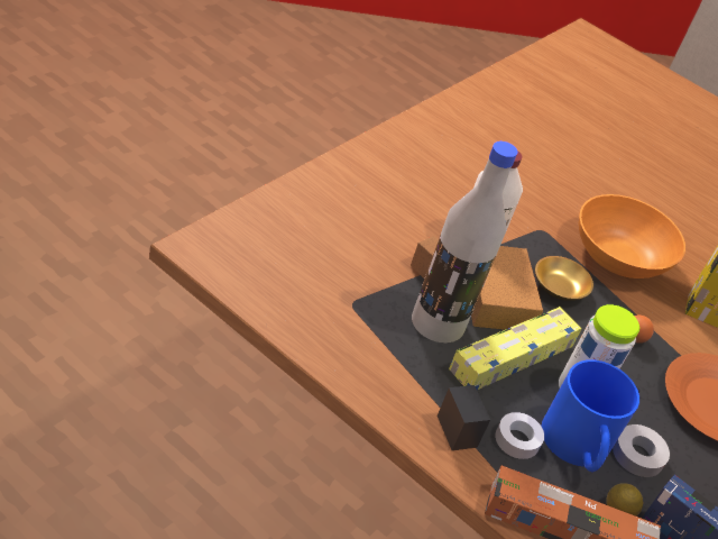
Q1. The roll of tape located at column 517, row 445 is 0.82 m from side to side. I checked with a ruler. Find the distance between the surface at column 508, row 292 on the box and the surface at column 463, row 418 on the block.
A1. About 0.26 m.

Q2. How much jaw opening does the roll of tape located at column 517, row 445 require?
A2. Roughly 0.05 m. The 0.82 m figure must have the wrong number or unit.

